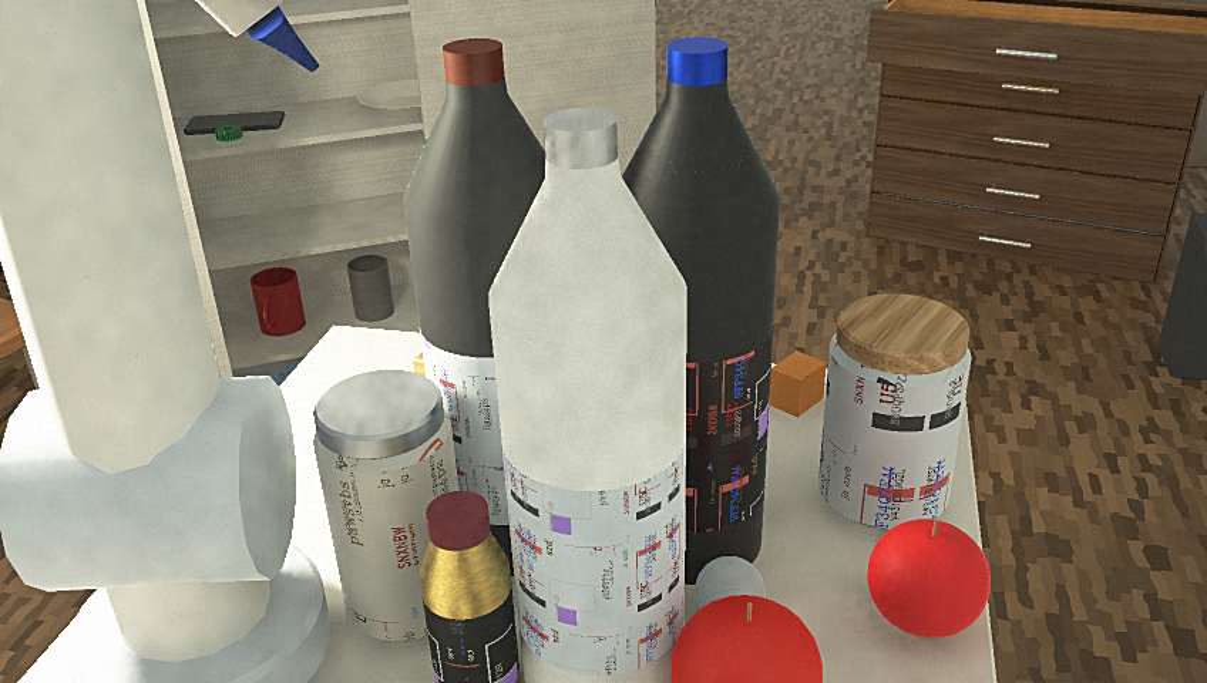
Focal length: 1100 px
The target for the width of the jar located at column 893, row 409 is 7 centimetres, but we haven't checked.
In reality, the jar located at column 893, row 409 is 8 centimetres wide.
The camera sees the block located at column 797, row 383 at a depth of 79 centimetres.
